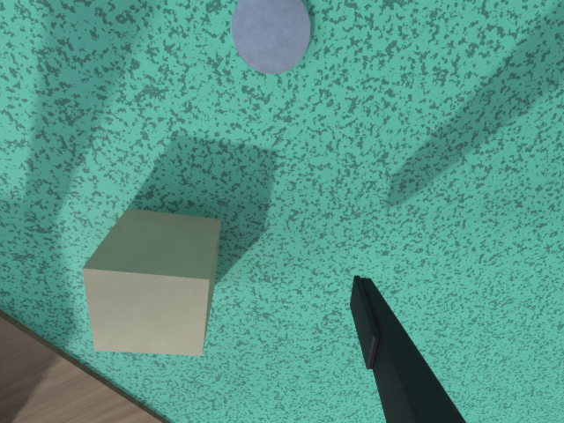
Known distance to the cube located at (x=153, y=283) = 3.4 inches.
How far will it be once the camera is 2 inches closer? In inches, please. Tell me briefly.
It works out to 1.4 inches.

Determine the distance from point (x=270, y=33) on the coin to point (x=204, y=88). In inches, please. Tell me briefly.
I get 1 inch.

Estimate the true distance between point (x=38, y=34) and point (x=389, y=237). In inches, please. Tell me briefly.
I get 5 inches.

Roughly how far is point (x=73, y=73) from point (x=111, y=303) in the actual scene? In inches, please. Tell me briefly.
2.5 inches

